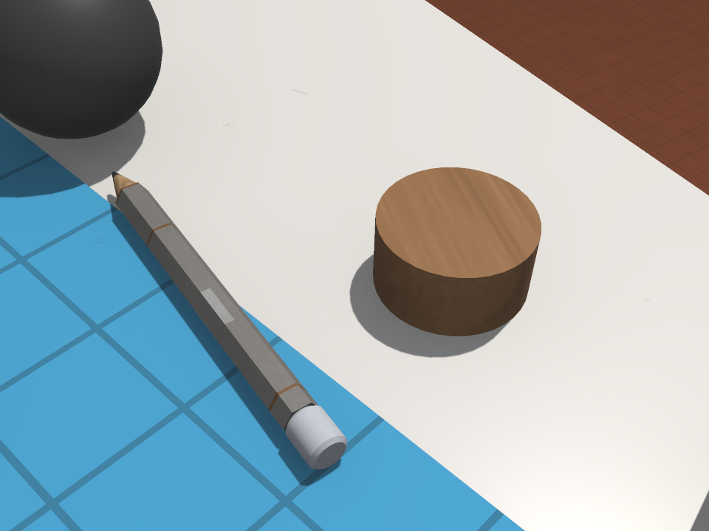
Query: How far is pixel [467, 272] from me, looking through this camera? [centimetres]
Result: 21 cm.
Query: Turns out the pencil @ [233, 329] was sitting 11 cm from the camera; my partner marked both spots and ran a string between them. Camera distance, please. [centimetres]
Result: 11 cm.
